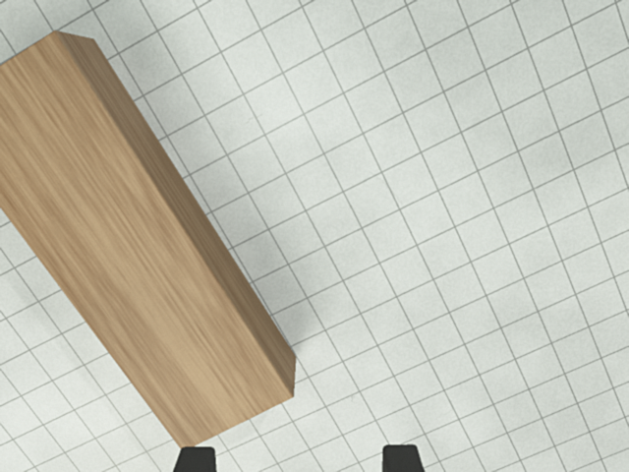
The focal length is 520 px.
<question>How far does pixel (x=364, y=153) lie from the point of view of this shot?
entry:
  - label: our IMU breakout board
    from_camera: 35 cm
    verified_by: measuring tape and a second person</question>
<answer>15.3 cm</answer>
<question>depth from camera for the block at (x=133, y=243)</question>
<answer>13.6 cm</answer>
